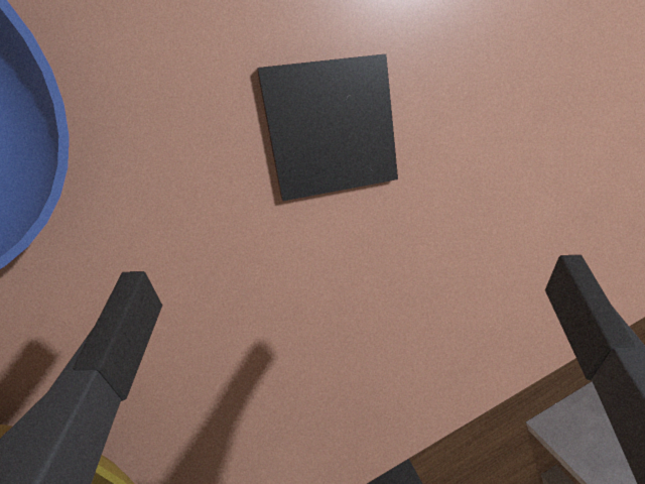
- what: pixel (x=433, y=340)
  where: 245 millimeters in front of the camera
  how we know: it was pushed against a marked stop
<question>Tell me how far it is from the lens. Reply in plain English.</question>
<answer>Based on your figure, 245 millimeters.</answer>
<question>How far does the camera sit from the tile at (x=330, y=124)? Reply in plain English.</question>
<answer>That's 191 millimeters.</answer>
